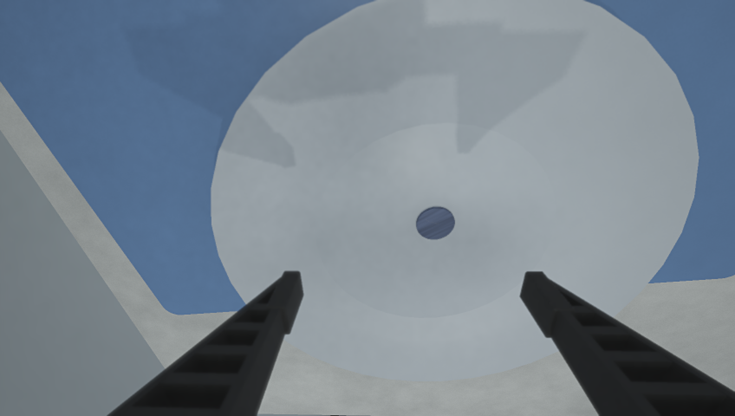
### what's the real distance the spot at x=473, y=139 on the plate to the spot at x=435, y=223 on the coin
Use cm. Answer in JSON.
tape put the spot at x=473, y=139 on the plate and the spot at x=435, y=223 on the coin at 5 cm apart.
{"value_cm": 5}

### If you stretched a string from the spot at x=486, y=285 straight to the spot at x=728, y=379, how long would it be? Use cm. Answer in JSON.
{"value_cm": 24.9}

